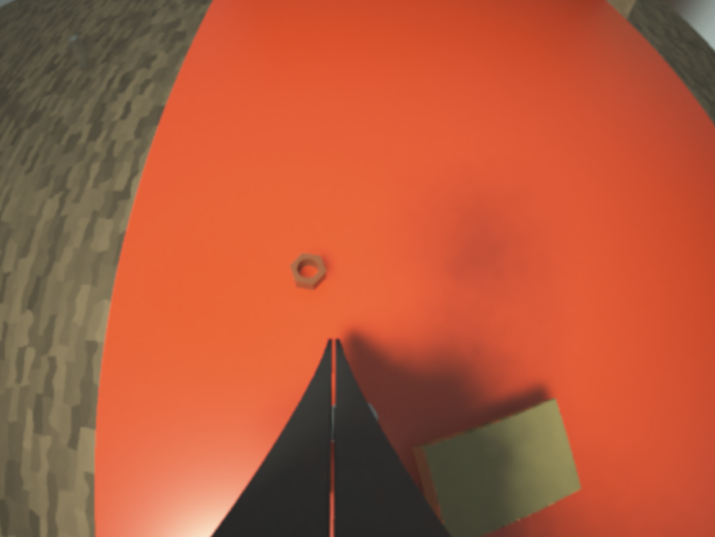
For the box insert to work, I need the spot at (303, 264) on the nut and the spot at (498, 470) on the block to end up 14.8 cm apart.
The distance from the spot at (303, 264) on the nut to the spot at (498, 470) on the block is 13.3 cm.
